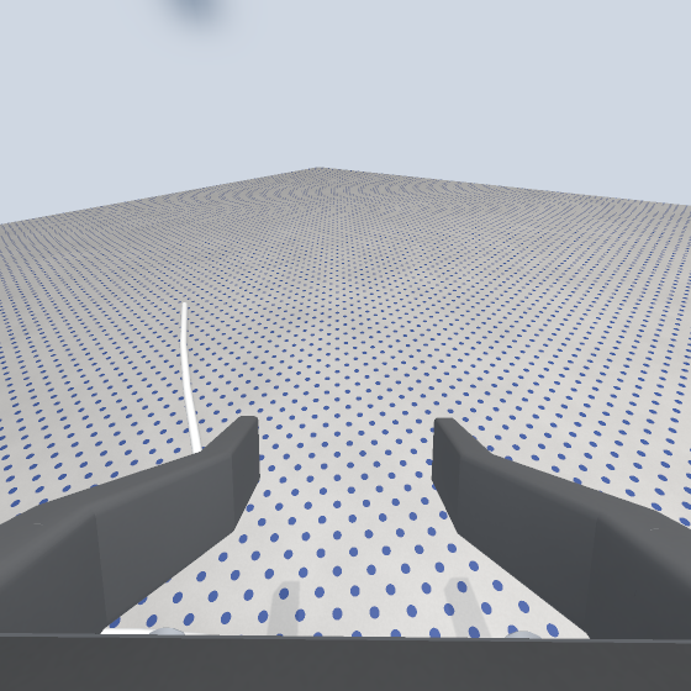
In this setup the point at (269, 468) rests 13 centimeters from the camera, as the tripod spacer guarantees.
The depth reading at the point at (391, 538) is 10.7 centimeters.
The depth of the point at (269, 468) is 13 centimeters.
